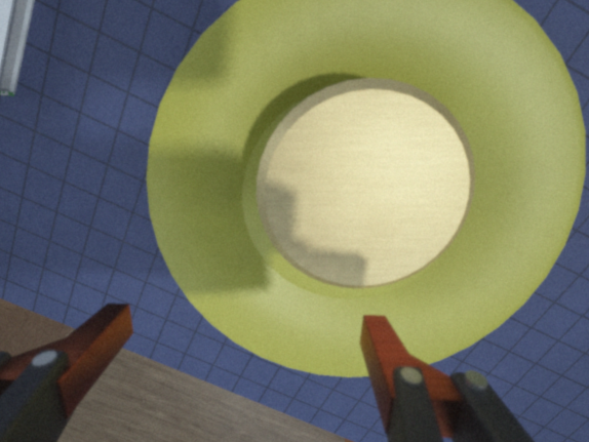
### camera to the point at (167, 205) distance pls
14 cm

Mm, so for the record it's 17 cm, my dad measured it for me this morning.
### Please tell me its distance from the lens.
17 cm

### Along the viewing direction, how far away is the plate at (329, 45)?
15 cm

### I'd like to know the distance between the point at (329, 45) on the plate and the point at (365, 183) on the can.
7 cm

